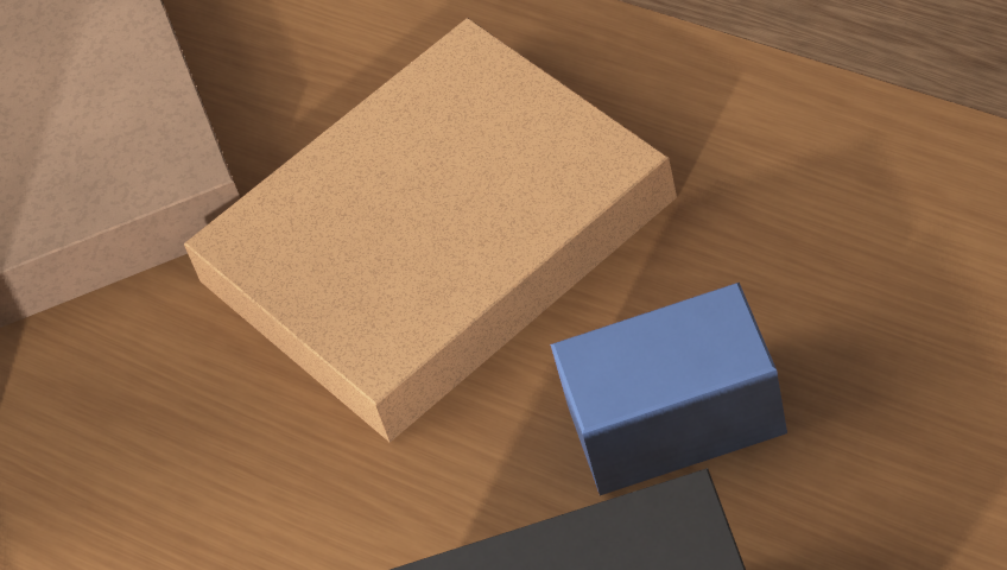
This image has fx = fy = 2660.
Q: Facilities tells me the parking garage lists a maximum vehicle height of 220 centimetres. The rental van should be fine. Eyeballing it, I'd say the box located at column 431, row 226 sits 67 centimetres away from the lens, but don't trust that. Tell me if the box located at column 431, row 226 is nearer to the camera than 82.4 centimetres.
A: No
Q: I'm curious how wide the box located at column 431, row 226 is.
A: 17.5 centimetres
